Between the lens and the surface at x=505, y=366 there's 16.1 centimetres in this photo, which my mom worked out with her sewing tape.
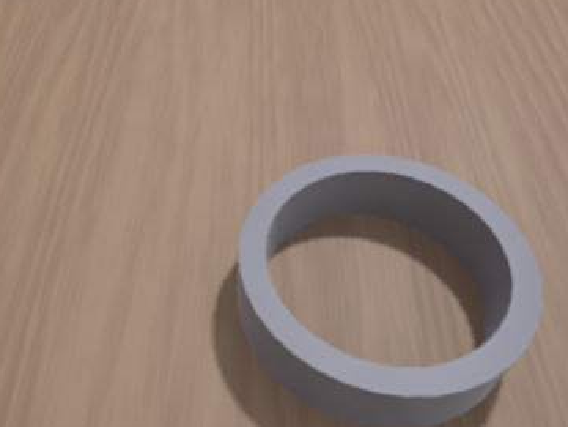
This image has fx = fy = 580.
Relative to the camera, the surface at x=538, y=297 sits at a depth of 17.7 centimetres.
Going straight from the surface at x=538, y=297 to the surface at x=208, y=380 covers 9.8 centimetres.
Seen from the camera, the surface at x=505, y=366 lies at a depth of 16.1 centimetres.
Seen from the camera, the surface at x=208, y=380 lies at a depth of 17.3 centimetres.
